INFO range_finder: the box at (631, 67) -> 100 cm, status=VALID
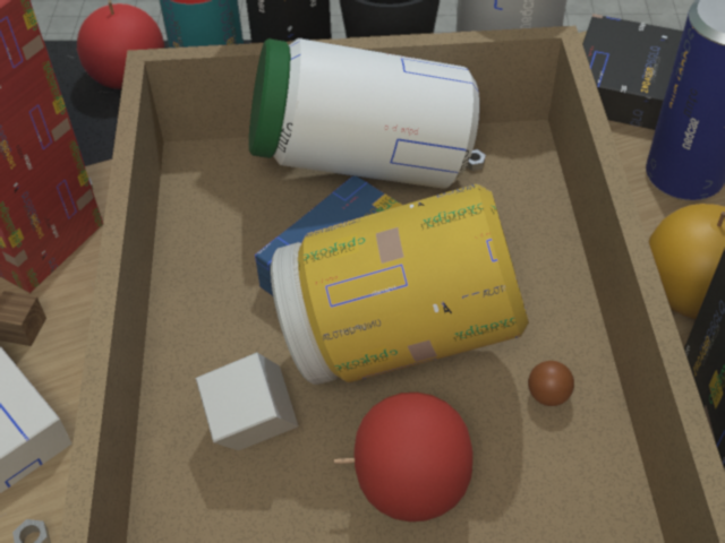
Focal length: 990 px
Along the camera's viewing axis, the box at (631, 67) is 100 cm out.
